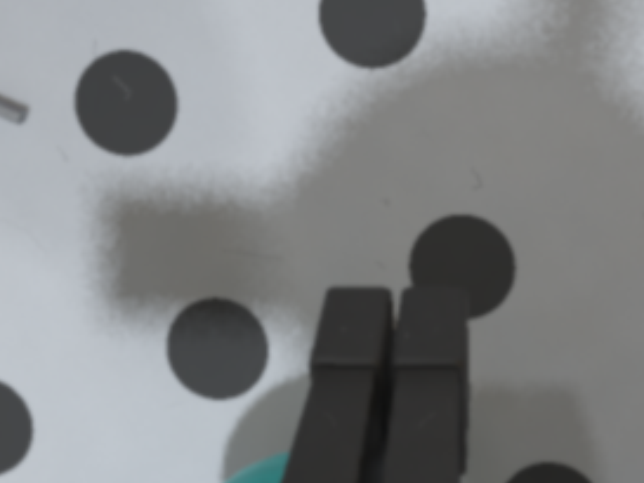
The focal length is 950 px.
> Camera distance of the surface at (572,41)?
164 mm
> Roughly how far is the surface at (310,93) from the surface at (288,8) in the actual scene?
16 mm
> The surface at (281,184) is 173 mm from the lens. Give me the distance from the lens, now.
173 mm
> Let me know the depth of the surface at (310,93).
169 mm
